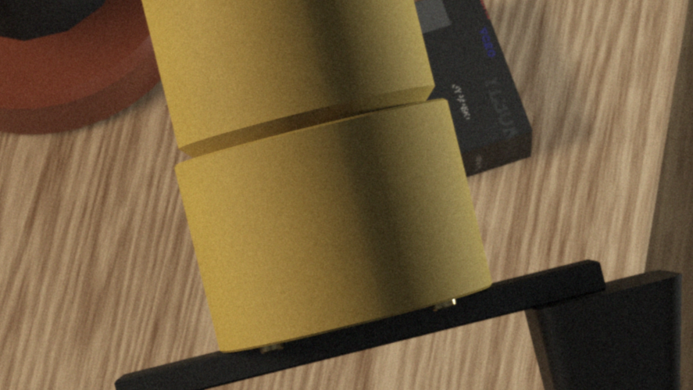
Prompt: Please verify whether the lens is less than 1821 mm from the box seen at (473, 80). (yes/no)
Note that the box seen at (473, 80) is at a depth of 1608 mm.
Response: yes

